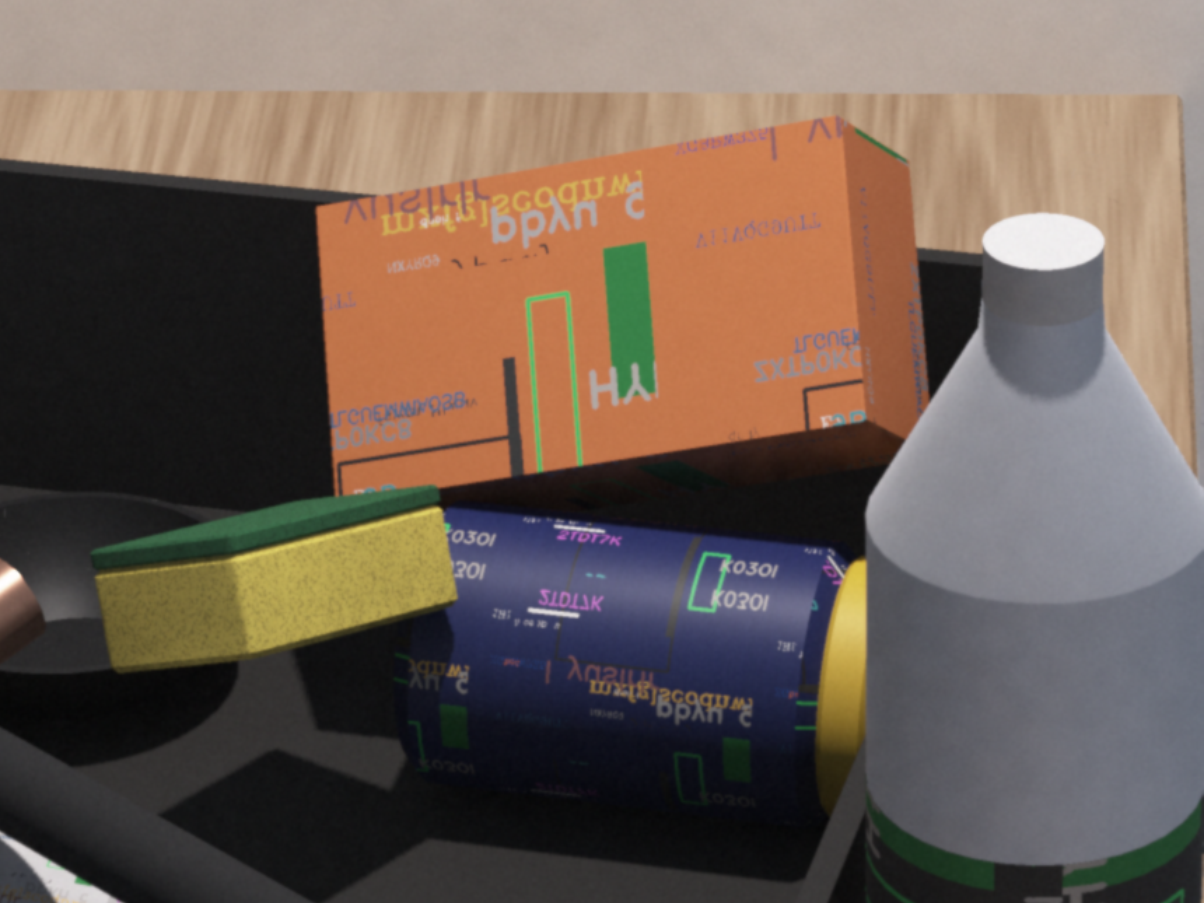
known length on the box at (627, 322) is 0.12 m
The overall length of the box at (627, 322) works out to 0.12 m.
